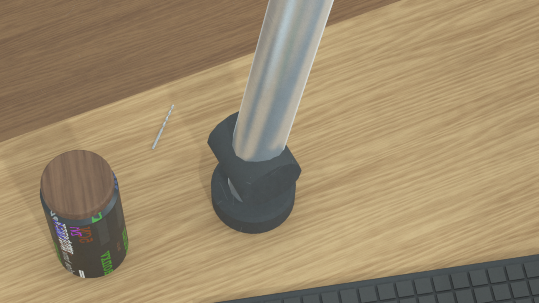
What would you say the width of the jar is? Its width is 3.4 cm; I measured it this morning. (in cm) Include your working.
Actual size ≈ 3.4 cm (as stated)
No estimate is needed, so the answer is 3.4 cm.
